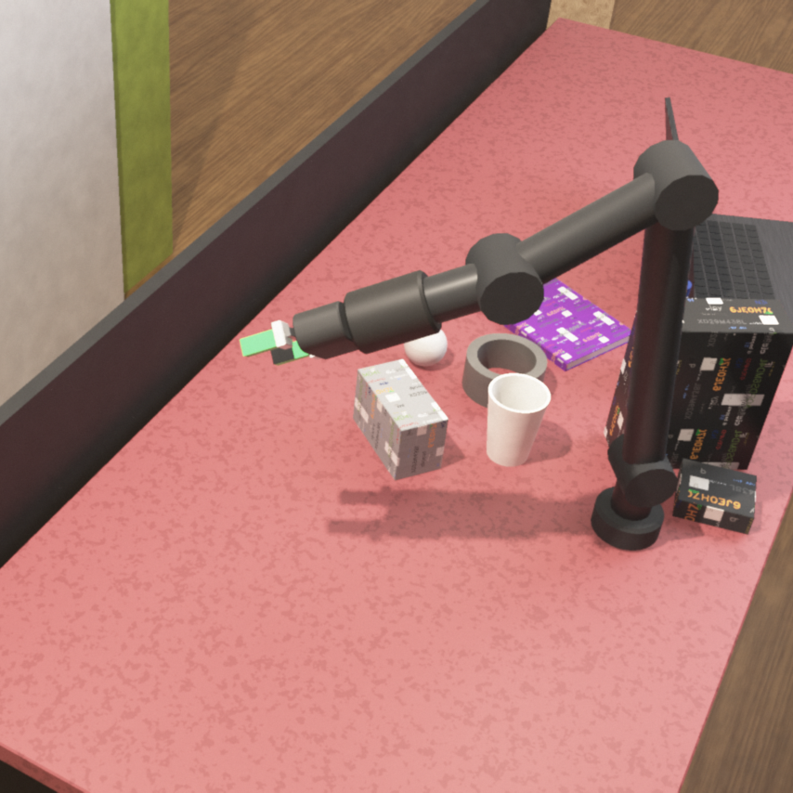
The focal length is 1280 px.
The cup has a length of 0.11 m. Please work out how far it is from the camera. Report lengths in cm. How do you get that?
Actual size = 11.0 cm, as given
Endpoints: (493, 461), (526, 375)
Apparent size = √((526 − 493)² + (461 − 375)²) = 92 px
Depth = focal length × actual size ÷ apparent size = 1280 × 11.0 ÷ 92 = 153.0 cm
